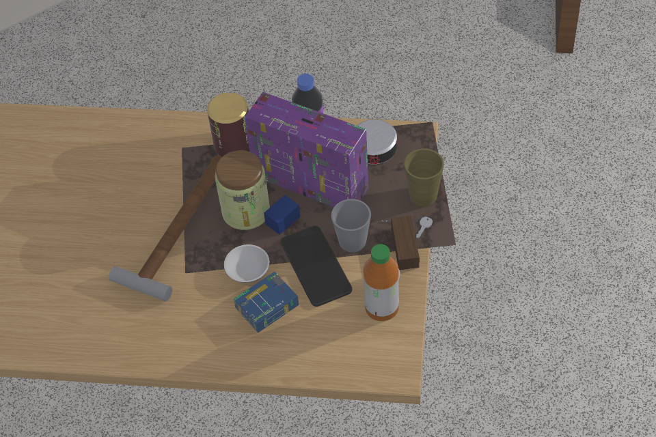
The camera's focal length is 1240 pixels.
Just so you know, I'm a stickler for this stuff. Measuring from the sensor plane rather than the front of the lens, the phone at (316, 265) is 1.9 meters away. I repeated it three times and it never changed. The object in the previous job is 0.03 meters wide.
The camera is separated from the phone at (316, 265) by 1.9 meters.
